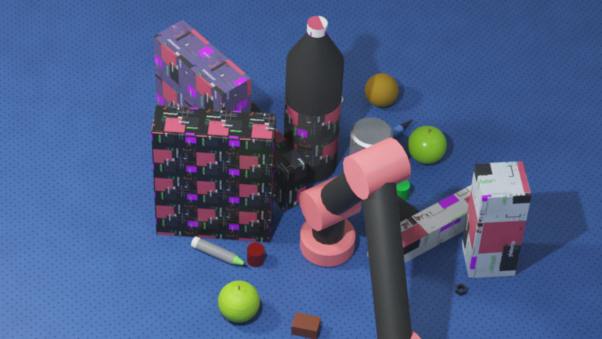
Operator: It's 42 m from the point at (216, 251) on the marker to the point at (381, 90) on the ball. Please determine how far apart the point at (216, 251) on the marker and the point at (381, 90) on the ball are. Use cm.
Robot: It looks closer to 42 cm, so I'd double-check that 42 m.
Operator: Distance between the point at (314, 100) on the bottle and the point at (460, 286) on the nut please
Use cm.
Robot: 36 cm
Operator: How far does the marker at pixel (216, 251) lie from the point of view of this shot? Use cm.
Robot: 256 cm
